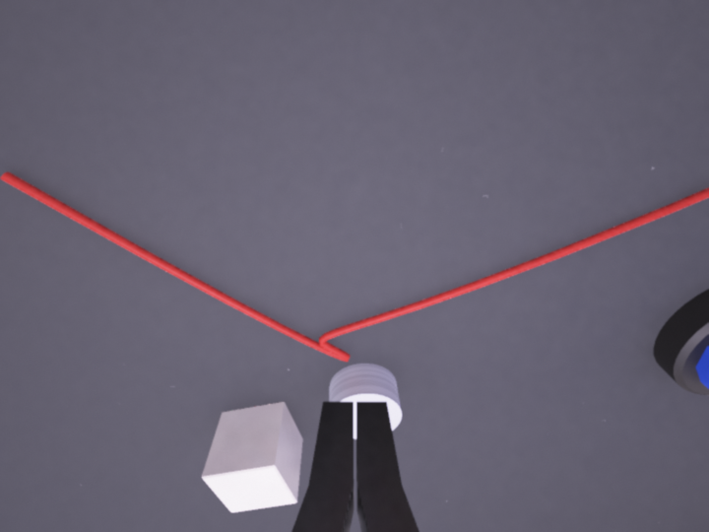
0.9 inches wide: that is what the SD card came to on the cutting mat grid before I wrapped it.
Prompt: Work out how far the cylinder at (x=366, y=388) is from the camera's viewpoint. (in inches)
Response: 8.6

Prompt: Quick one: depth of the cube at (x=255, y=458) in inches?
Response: 8.7

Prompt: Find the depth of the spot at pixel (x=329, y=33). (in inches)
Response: 5.4

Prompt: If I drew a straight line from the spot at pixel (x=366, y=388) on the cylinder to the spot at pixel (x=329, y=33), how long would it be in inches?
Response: 7.3

